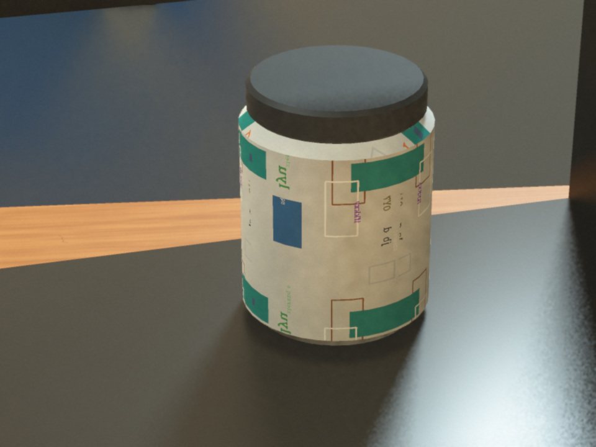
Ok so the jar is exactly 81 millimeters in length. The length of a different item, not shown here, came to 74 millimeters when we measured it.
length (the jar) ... 81 millimeters.
